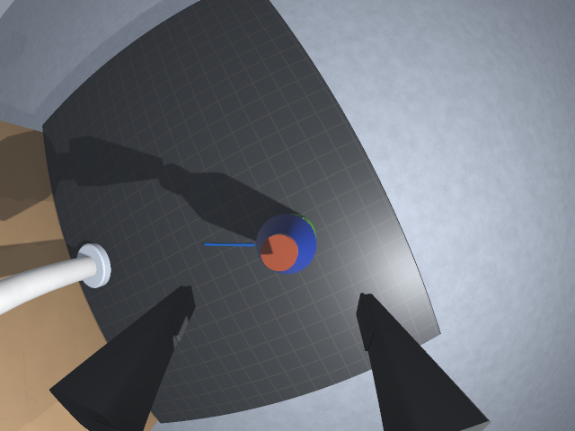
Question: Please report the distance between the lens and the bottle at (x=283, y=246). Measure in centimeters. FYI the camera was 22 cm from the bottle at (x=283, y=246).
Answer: 22

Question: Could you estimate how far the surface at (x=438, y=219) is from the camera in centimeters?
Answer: 105.1

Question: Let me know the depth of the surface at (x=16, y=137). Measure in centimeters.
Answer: 41.1

